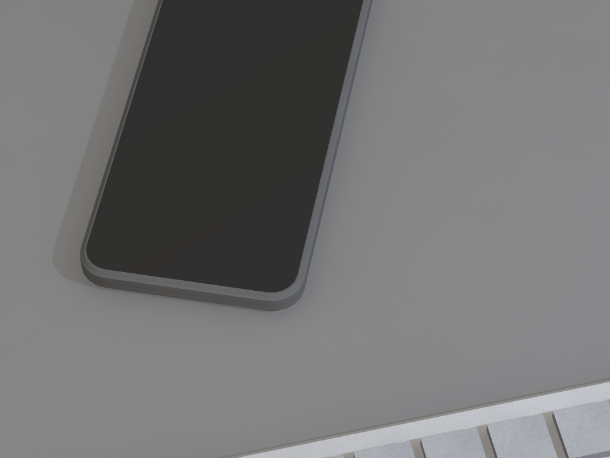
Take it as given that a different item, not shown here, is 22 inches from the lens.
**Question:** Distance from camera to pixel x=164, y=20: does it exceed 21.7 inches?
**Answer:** Yes.

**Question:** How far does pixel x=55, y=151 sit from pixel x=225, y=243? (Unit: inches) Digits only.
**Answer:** 2.8

